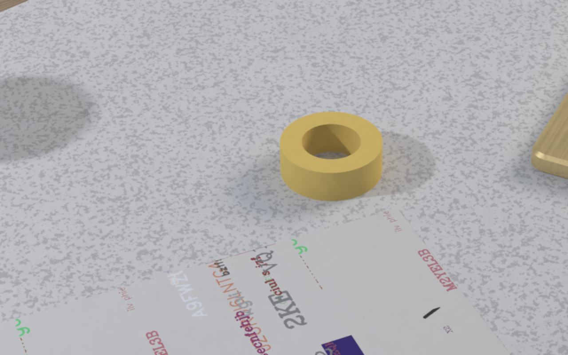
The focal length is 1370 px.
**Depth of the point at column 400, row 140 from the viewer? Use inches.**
About 30 inches

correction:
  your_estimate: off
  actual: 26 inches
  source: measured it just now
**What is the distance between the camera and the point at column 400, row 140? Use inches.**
26 inches

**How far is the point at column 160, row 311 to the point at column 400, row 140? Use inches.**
About 6 inches

